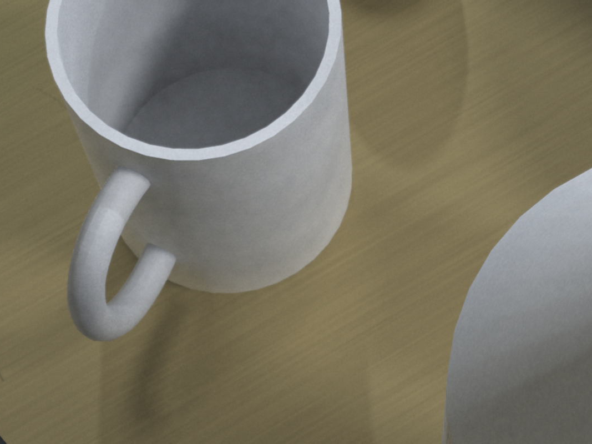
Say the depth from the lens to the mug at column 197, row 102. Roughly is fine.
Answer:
~57 cm.
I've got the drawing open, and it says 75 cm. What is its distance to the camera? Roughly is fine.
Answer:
75 cm.
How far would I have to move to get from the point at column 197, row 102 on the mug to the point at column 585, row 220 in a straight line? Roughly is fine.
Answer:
~39 cm.
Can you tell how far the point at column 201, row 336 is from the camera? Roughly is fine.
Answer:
~72 cm.
